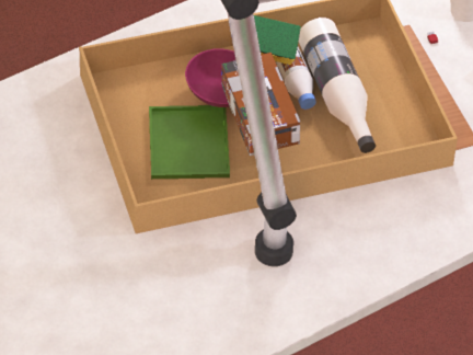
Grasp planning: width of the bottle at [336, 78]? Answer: 7cm.
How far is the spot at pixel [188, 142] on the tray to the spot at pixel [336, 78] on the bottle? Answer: 30cm.
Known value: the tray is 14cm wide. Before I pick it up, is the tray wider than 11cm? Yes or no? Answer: Yes.
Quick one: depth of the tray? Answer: 418cm.
